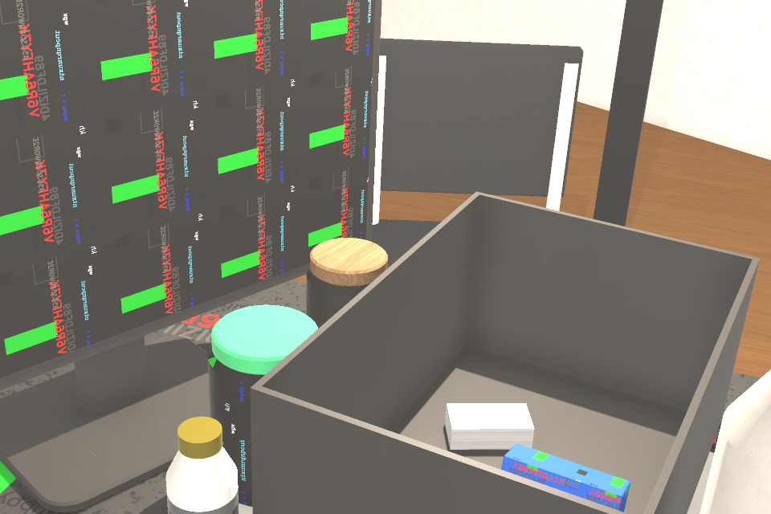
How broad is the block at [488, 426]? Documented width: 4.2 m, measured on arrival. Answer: About 4.2 centimeters, going by the photo. Is 4.2 m a typo?
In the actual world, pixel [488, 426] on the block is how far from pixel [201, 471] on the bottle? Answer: 28.5 centimeters
